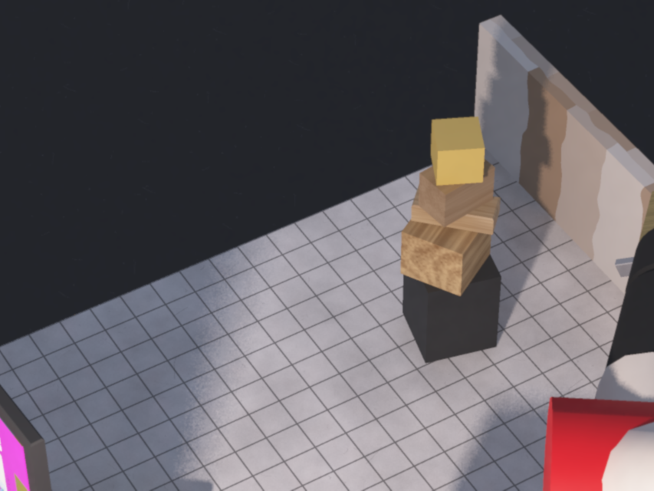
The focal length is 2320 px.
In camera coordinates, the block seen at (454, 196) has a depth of 1.62 metres.
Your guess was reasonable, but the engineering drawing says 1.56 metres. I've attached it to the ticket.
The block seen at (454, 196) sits 1.56 metres from the camera.
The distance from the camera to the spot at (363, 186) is 2.98 metres.
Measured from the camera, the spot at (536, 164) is 1.75 metres away.
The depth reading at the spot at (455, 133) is 1.55 metres.
